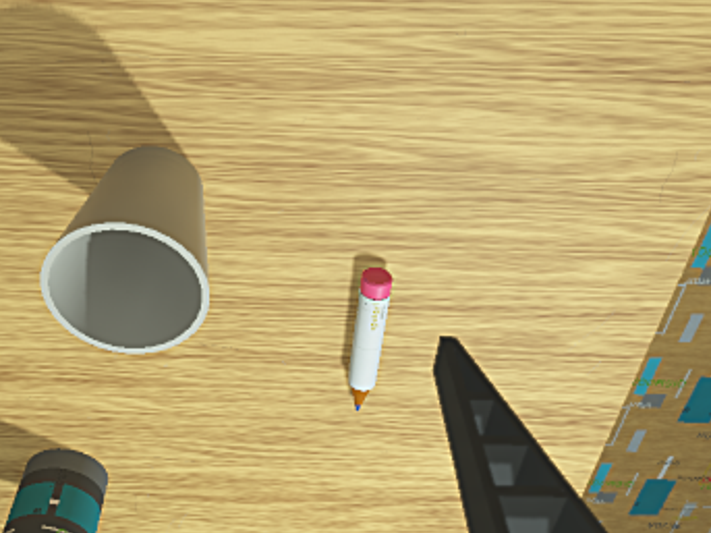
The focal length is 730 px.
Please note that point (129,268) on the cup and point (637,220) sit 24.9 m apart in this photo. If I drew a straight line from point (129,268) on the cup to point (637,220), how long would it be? It looks closer to 24.9 centimeters, so I'd double-check that 24.9 m.
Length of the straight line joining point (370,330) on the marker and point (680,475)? 182.2 centimeters
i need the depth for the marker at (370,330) 38.9 centimeters
